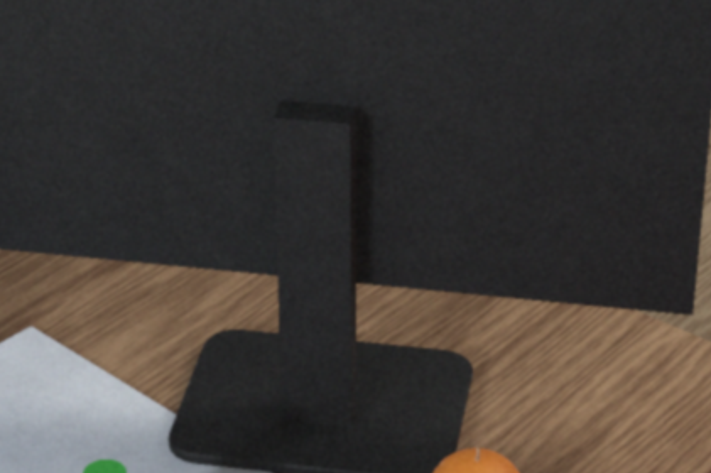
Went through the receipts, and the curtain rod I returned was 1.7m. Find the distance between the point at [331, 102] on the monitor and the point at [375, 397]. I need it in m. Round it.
about 0.3m

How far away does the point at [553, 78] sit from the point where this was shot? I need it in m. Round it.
about 1.6m

